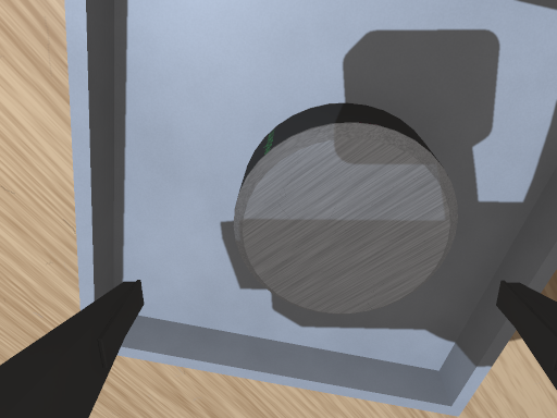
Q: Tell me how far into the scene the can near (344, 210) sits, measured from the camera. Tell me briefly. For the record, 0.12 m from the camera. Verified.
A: According to the information above, 0.12 m.
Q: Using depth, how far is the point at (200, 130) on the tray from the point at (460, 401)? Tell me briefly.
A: Straight line: 0.15 m.
